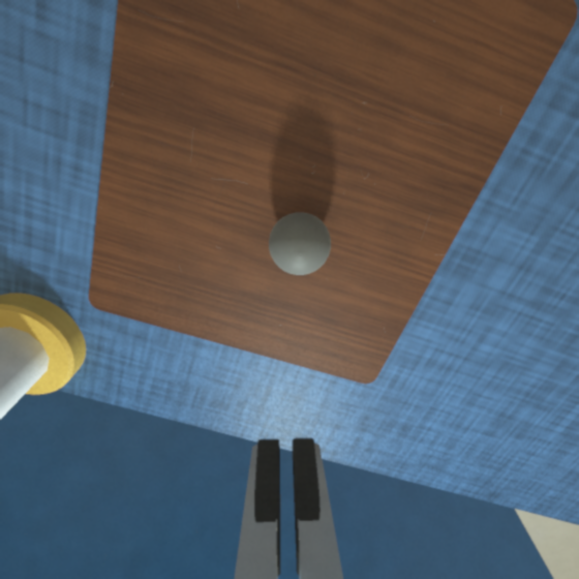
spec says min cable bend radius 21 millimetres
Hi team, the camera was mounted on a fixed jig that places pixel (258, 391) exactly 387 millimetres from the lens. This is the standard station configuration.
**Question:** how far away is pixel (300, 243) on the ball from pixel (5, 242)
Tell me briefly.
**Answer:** 265 millimetres

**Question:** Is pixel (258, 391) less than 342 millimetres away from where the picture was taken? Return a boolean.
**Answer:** False

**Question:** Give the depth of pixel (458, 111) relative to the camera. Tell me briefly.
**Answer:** The camera is 266 millimetres from pixel (458, 111).

